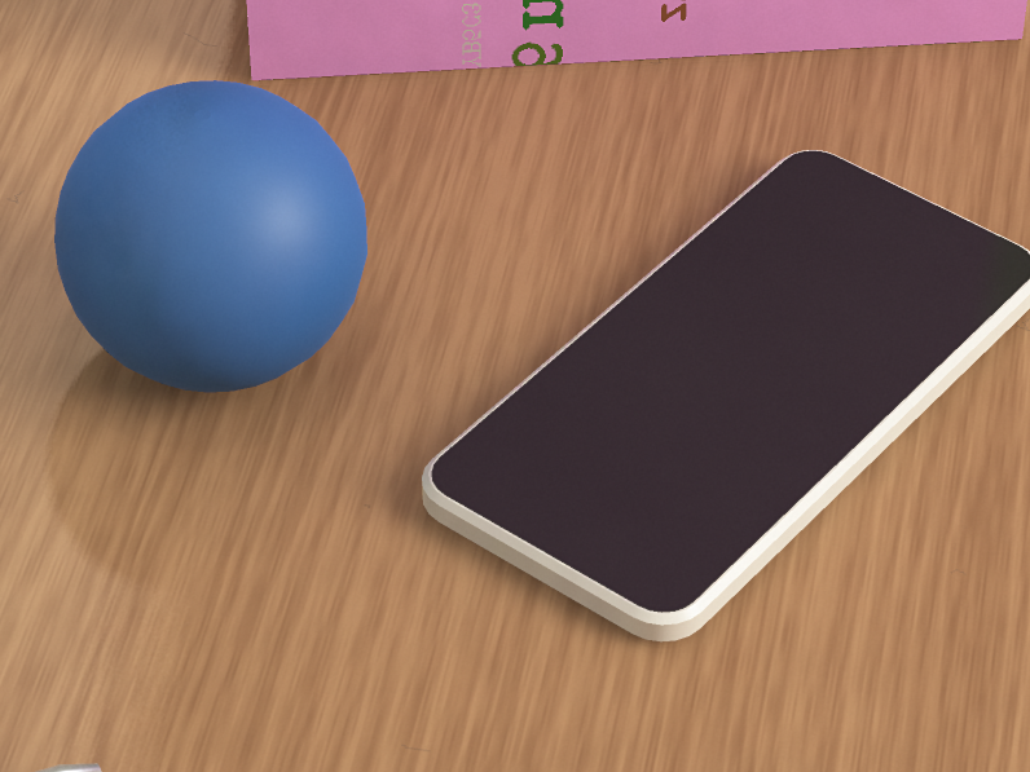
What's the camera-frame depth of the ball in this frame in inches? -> 28.2 inches
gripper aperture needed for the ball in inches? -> 2.6 inches
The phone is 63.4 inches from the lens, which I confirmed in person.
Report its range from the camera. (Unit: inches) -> 63.4 inches
